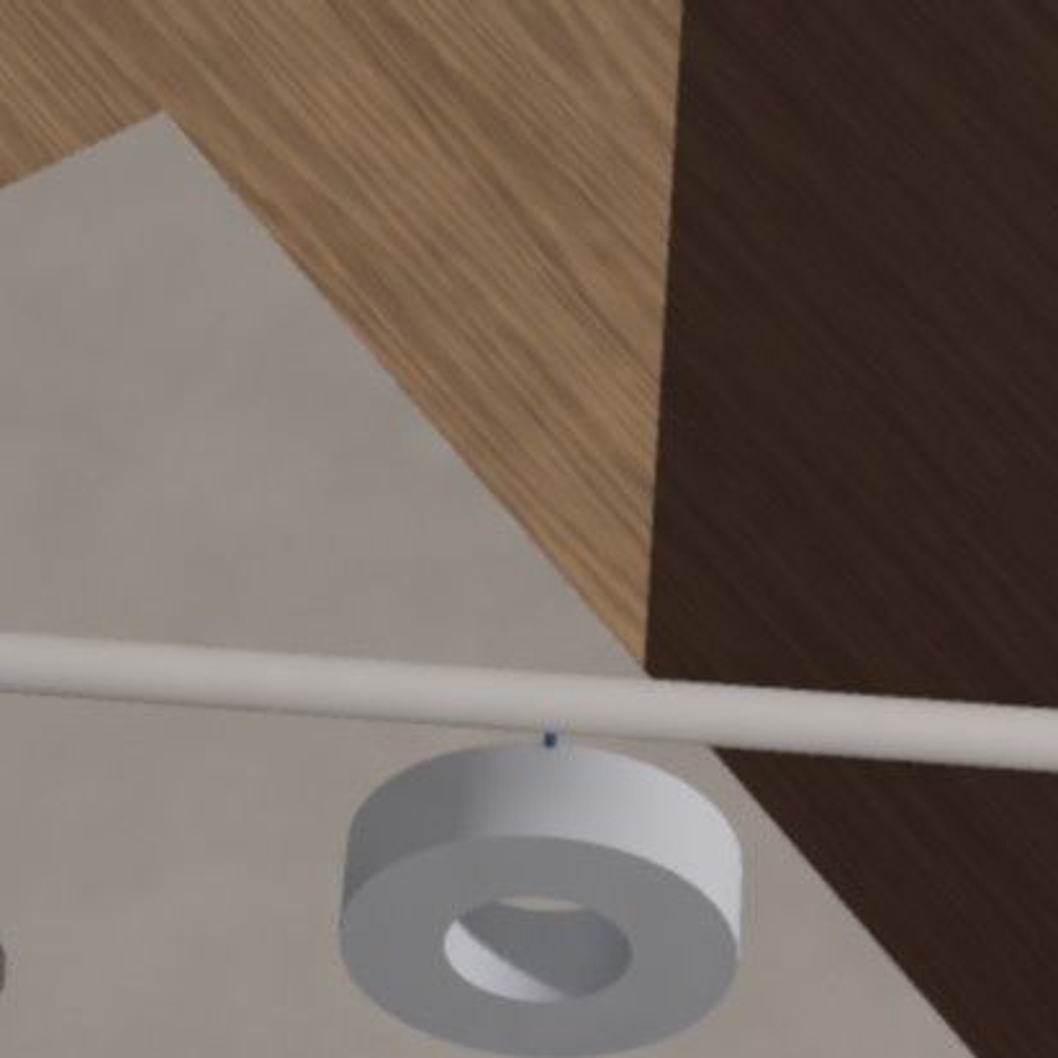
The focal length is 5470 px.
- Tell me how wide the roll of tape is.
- Approx. 6.7 centimetres
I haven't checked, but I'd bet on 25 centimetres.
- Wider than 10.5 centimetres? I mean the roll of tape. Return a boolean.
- False
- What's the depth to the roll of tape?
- Approx. 90.8 centimetres
